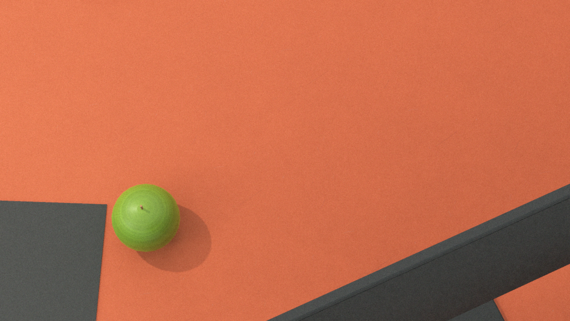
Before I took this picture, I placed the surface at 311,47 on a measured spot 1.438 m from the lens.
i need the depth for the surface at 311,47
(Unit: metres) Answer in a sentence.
The surface at 311,47 has a depth from the camera of 1.438 m.
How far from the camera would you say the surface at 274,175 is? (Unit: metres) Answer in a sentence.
The camera depth at the surface at 274,175 is 1.378 m.
